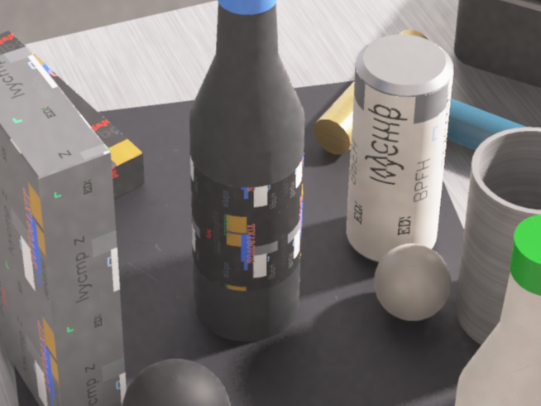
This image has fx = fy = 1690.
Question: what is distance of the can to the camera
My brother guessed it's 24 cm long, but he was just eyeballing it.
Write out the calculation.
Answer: True size ≈ 12.6 cm
Opposite edges: (394, 248), (405, 35)
Size in pixels = √((405 − 394)² + (248 − 35)²) = 213 px
Depth = focal length × true size ÷ size in pixels = 1690 × 12.6 ÷ 213 = 100.0 cm
